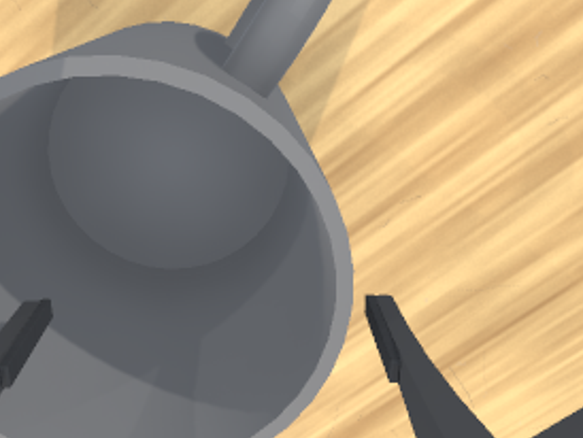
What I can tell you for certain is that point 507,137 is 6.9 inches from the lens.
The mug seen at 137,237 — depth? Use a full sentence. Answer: In camera coordinates, the mug seen at 137,237 has a depth of 6.8 inches.
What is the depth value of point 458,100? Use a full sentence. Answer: Relative to the camera, point 458,100 sits at a depth of 6.7 inches.
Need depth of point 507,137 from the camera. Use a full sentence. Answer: Along the camera's viewing axis, point 507,137 is 6.9 inches out.
